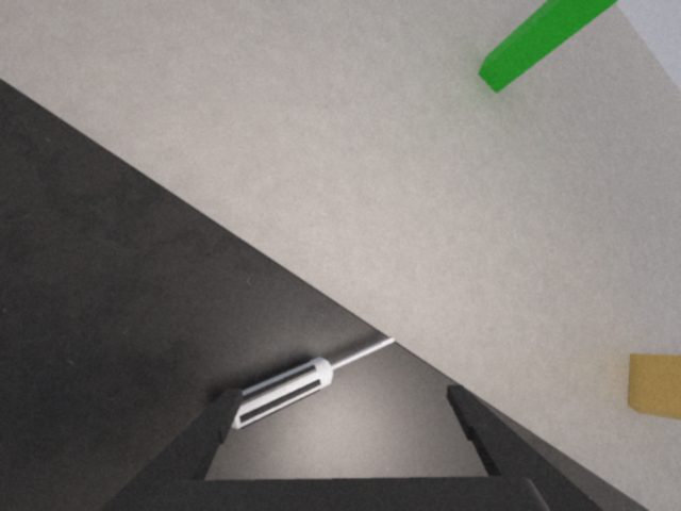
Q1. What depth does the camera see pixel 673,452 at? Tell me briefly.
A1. About 172.2 cm from the camera.

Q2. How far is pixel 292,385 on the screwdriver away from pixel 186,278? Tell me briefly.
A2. The distance is about 8.4 cm.

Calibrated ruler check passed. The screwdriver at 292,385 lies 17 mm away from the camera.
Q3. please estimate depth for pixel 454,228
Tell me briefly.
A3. About 135.4 cm.

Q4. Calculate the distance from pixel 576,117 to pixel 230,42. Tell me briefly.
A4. They're about 220.8 cm apart.

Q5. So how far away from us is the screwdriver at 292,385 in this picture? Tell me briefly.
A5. About 17.4 cm, going by the photo. Is 17 mm a typo?

